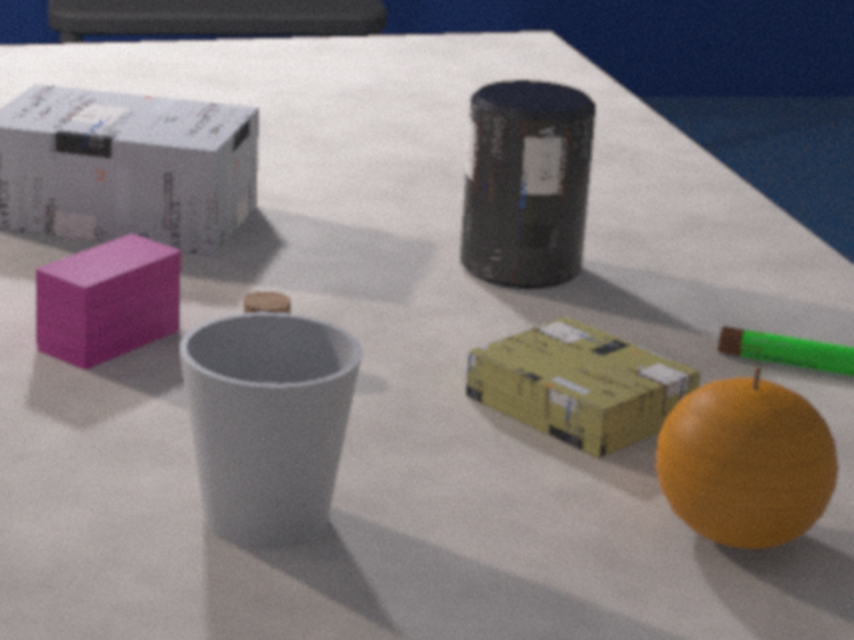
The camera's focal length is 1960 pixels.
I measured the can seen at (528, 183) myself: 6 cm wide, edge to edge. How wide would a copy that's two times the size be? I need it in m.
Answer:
That would be 0.12 metres.
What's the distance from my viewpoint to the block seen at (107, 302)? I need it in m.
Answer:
That's 0.844 metres.
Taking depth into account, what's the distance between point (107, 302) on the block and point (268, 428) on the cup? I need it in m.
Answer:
0.181 metres
